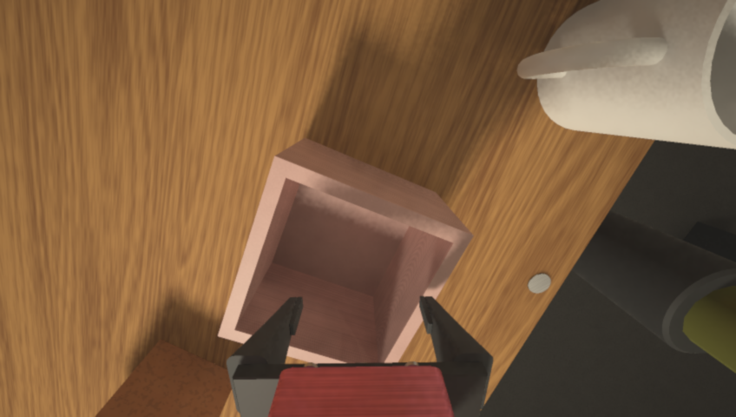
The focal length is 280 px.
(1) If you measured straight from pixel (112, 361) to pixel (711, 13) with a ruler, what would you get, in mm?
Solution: They're about 447 millimeters apart.
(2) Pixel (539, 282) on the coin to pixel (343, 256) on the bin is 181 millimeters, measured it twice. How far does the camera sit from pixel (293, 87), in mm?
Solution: The depth is 200 millimeters.
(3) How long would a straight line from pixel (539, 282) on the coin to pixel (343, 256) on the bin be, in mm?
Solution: I get 181 millimeters.
